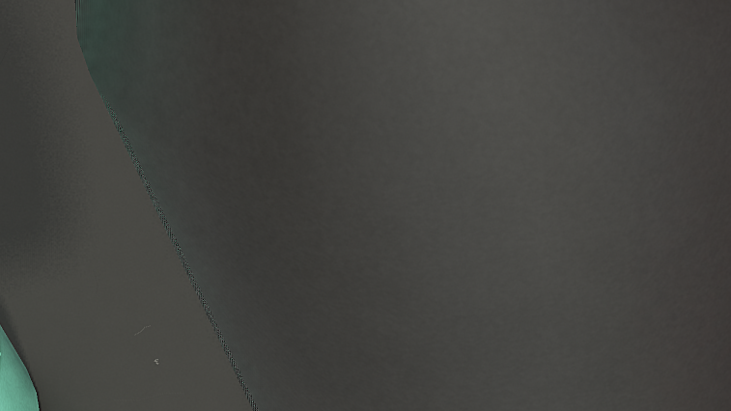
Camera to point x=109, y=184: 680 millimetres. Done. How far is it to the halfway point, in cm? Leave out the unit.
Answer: 34
